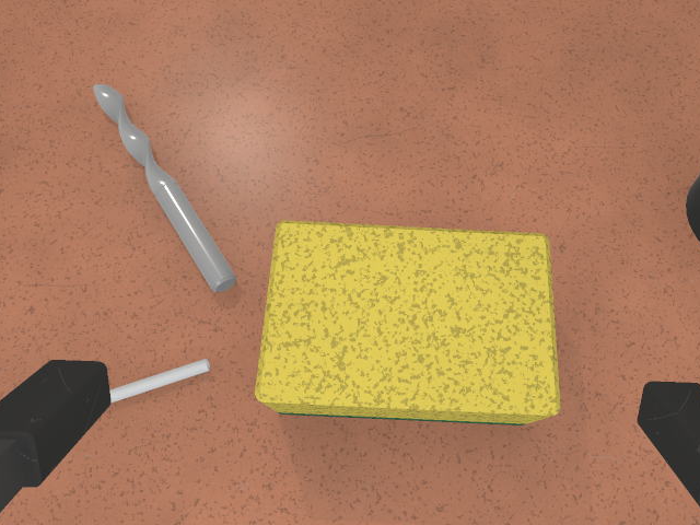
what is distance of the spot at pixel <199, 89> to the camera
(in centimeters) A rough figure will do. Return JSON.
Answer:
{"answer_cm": 25}
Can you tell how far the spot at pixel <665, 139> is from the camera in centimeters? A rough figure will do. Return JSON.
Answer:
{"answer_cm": 24}
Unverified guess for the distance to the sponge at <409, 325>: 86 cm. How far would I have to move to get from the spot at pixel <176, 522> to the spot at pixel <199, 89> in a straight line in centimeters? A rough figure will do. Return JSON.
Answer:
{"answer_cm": 18}
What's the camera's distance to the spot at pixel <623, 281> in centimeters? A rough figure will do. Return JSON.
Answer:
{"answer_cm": 21}
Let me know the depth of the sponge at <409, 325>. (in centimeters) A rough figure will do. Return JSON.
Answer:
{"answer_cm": 17}
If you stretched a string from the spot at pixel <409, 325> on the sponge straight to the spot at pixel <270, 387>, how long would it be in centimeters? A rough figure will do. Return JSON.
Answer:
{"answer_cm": 5}
